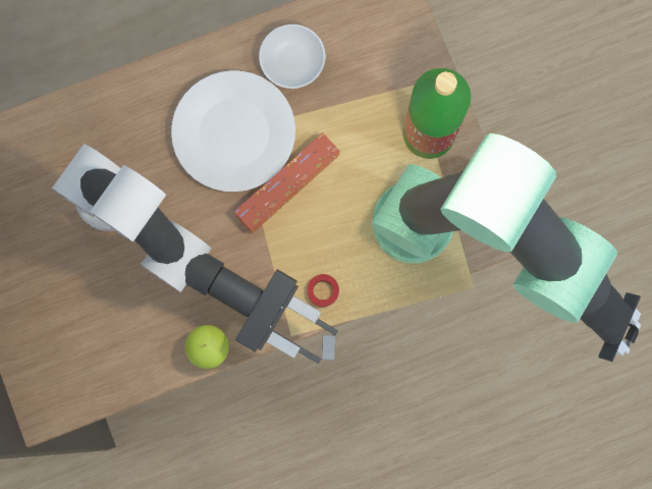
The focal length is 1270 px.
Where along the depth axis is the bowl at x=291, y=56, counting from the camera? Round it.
Roughly 2.1m
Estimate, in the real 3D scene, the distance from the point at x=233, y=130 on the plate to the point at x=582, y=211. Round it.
Roughly 1.1m
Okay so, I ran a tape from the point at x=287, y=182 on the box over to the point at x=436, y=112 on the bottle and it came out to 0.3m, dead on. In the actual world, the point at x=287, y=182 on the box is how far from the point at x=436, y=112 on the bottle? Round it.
0.3m
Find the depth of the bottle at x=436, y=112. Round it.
Roughly 1.7m
